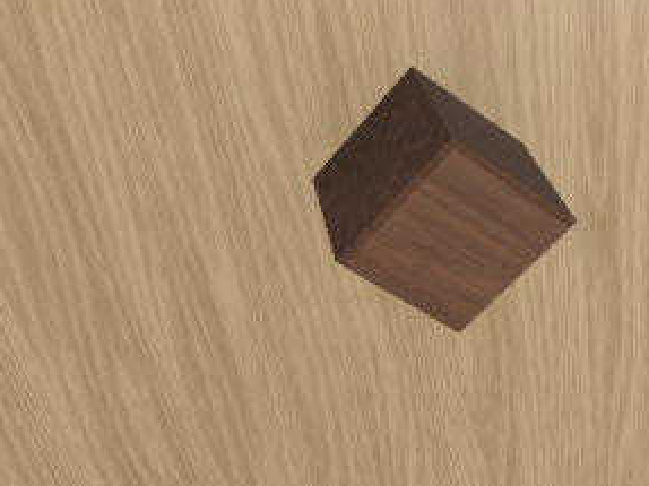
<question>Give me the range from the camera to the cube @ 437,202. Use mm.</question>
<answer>201</answer>
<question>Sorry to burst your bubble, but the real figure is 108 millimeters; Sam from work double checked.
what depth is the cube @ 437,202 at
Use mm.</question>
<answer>108</answer>
